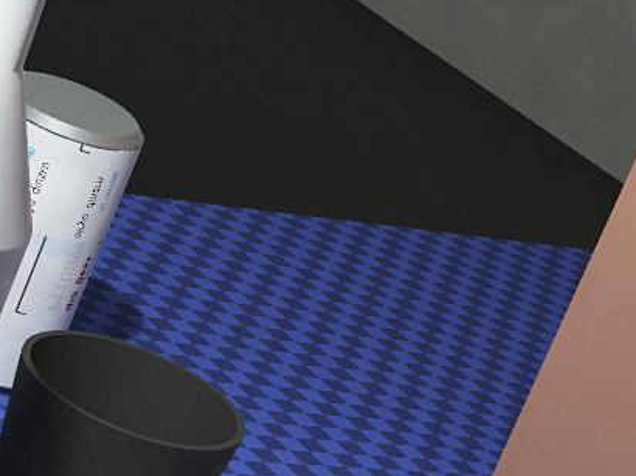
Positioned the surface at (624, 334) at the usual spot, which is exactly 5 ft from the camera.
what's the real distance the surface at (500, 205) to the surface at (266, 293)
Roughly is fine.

10 ft

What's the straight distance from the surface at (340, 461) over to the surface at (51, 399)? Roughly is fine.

1 ft

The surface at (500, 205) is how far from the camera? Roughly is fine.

15 ft

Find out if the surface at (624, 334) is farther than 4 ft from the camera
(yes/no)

Yes

